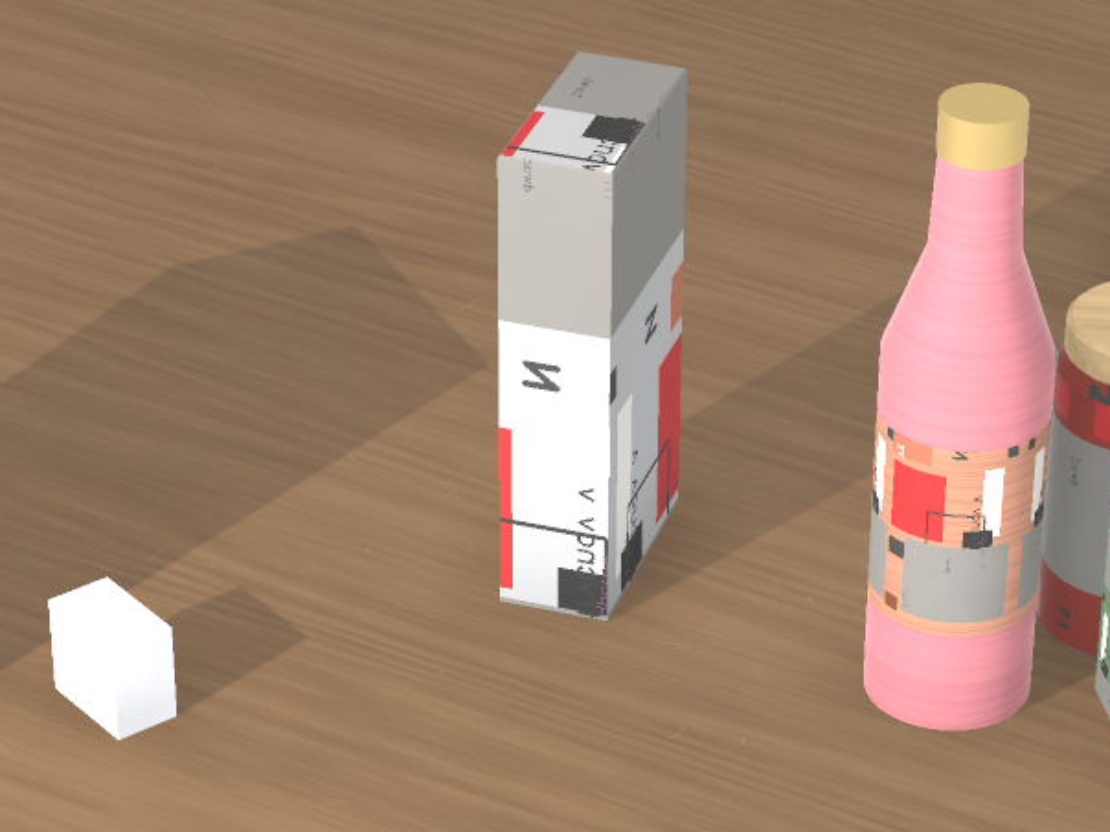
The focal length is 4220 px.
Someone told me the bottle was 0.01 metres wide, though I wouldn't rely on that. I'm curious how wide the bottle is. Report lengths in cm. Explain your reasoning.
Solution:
Distance ≈ 143.4 cm
Opposite edges: (876, 400), (1051, 412)
Span in pixels = sqrt((1051 - 876)^2 + (412 - 400)^2) = 175 px
Physical span = distance * span in pixels / focal length = 143.4 * 175 / 4220 = 5.9 cm
